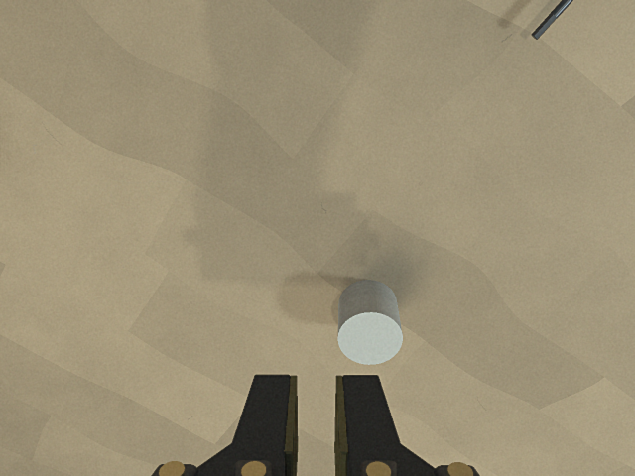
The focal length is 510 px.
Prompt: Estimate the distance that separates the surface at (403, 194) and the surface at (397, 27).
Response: 76 mm

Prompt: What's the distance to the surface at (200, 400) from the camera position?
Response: 311 mm

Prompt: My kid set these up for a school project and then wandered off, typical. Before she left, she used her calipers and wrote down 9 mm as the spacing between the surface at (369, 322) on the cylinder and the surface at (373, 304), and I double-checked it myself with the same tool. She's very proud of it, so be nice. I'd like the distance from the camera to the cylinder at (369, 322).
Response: 241 mm

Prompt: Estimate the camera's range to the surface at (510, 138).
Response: 228 mm

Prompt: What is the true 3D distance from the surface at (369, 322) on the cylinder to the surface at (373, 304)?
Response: 9 mm

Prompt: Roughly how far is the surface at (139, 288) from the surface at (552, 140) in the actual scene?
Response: 220 mm

